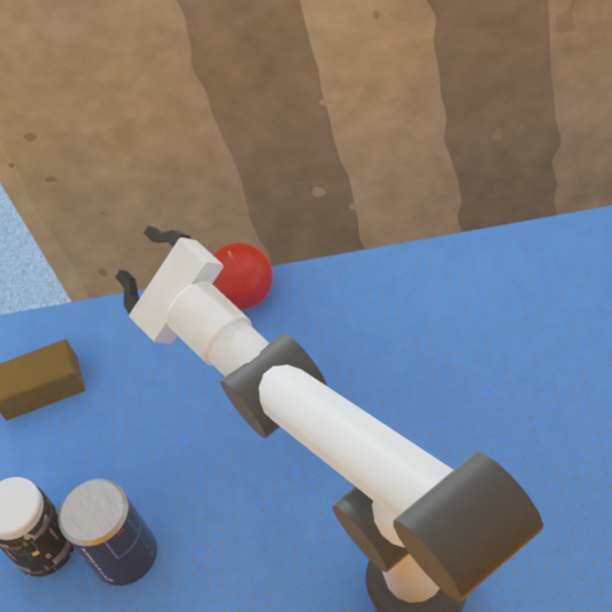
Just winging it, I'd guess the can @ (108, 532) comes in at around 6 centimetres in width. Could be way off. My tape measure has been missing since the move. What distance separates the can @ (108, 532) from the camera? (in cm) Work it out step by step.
Physical span: about 7.1 cm
Opposite edges: (79, 554), (137, 511)
Apparent span = sqrt((137 - 79)^2 + (554 - 511)^2) = 72 px
Focal length: about 1250 px
Depth = focal length * physical span / apparent span = 1250 * 7.1 / 72 = 123.3 cm
